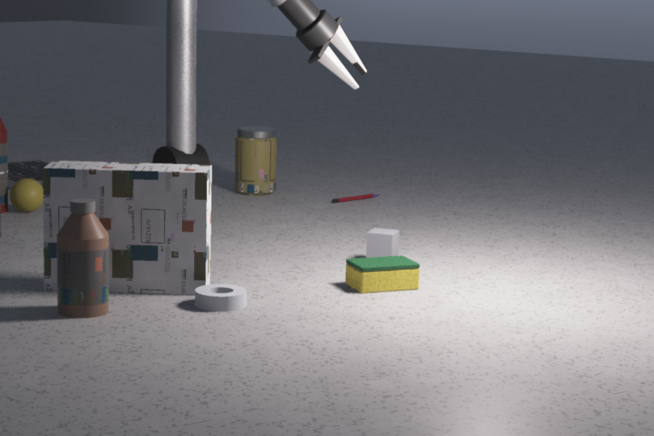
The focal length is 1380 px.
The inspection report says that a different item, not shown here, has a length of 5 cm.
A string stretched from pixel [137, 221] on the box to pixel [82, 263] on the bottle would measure 14 cm.
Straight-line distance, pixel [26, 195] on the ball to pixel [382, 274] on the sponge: 73 cm.
